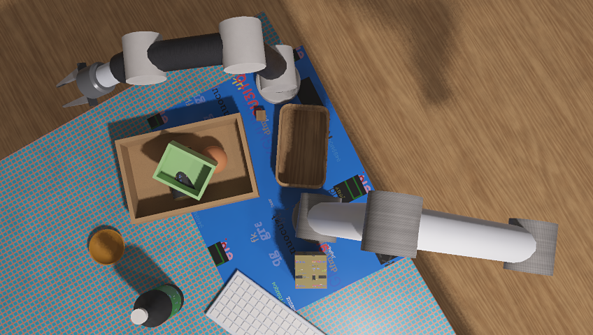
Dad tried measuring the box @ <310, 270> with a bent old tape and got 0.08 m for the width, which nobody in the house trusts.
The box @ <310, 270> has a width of 0.07 m.
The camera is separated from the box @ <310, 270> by 1.4 m.
